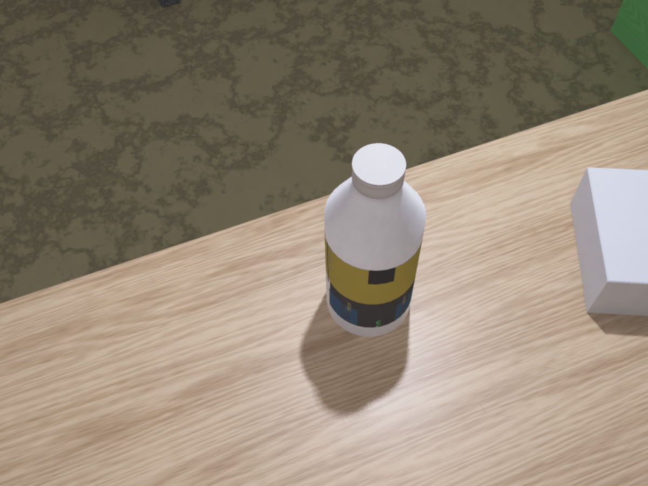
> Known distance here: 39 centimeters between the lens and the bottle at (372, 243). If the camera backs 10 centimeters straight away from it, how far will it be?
49 centimeters
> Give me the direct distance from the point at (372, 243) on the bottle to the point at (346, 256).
2 centimeters
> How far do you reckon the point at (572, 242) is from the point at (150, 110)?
143 centimeters
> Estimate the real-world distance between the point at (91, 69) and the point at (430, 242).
157 centimeters
